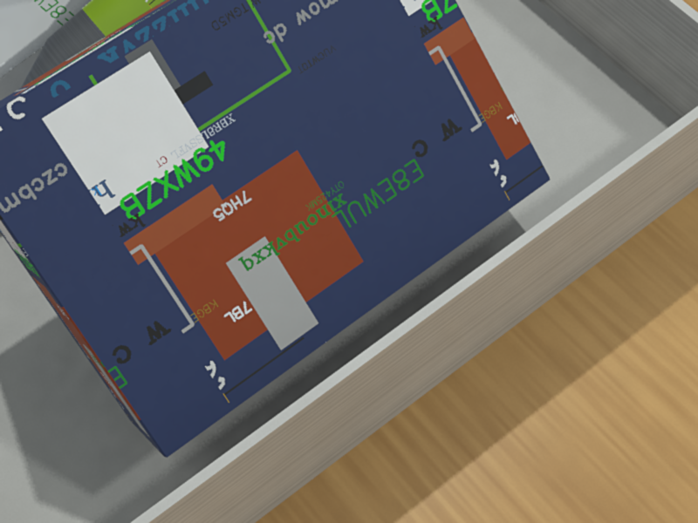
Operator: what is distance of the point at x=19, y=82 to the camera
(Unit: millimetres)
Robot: Approx. 676 millimeters
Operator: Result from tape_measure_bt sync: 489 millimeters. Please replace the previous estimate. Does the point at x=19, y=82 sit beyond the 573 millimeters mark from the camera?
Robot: No
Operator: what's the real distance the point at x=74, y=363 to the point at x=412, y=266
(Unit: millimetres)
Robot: Approx. 125 millimeters
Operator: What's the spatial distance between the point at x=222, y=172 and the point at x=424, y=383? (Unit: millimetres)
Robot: Approx. 100 millimeters
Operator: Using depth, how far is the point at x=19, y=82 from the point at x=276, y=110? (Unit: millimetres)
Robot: Approx. 164 millimeters
